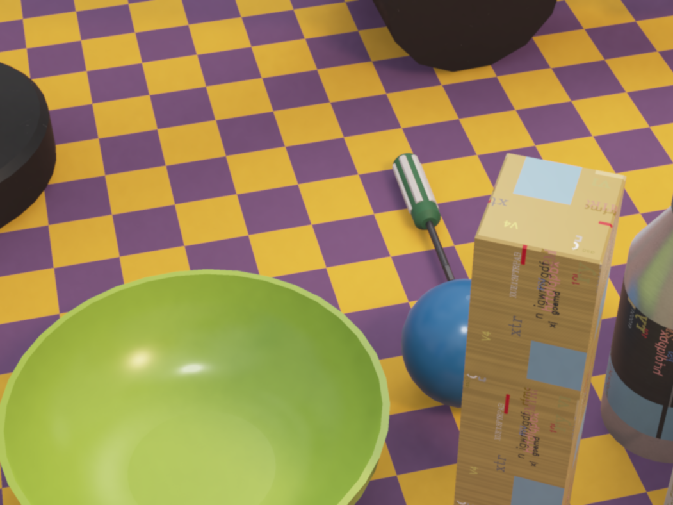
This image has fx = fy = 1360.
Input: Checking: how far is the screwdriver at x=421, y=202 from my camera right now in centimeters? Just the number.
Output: 69.3
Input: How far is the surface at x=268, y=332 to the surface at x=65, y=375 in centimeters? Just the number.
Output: 9.2
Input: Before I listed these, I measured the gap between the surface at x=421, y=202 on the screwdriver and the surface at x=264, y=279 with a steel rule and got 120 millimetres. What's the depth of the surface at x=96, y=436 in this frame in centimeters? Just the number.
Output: 59.5
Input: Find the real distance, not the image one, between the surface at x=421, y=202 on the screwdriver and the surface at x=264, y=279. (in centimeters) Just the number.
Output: 12
